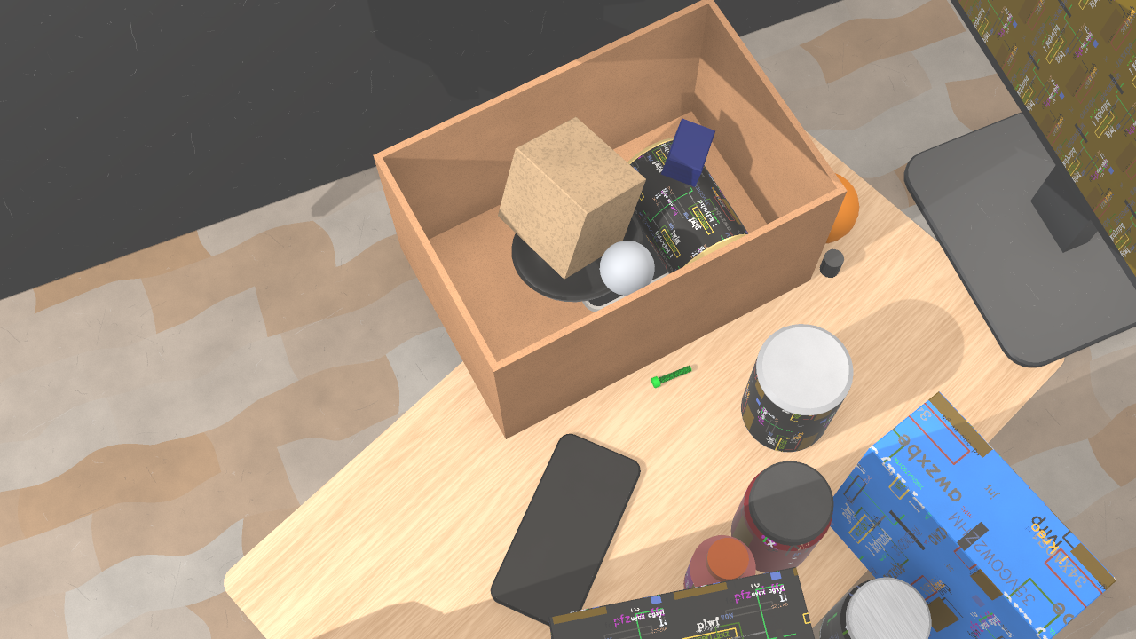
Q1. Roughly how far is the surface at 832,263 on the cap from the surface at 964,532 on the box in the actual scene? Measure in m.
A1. Approx. 0.324 m

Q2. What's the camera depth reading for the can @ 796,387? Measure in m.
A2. Approx. 0.993 m

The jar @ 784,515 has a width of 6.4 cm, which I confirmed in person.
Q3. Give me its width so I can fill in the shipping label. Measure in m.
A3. 0.064 m

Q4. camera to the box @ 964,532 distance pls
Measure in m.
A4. Approx. 0.867 m

